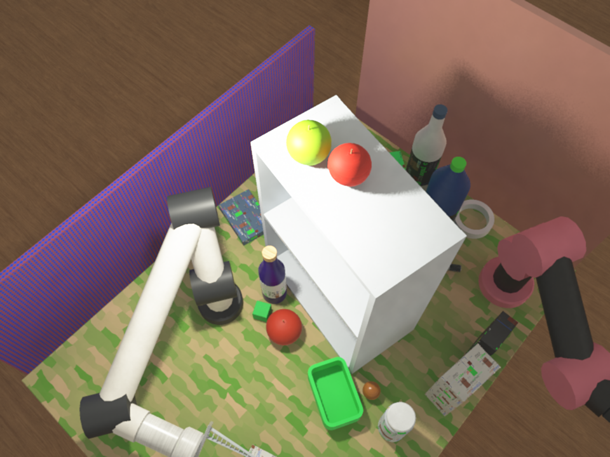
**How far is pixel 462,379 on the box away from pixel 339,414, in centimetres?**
28.9cm

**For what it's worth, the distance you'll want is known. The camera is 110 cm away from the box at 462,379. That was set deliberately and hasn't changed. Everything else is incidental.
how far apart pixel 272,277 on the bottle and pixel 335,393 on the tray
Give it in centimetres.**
29.4cm

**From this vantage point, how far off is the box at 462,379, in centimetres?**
110cm

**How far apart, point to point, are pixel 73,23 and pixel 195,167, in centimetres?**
193.7cm

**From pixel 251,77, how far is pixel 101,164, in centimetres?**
134.9cm

